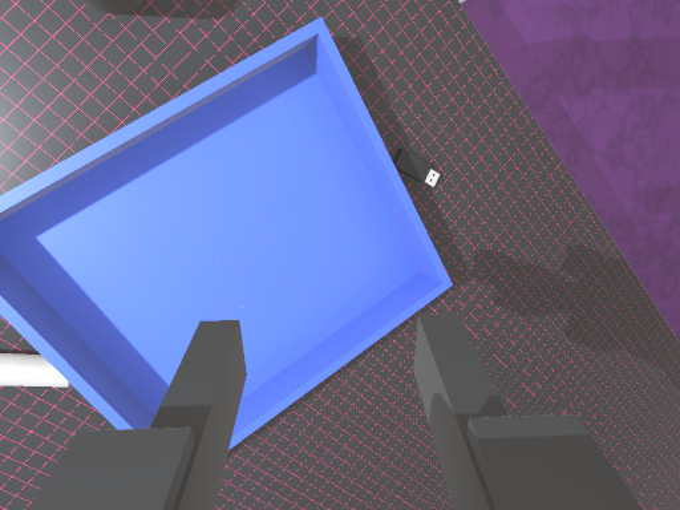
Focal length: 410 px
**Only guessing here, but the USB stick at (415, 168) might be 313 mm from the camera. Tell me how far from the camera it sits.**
Approx. 350 mm

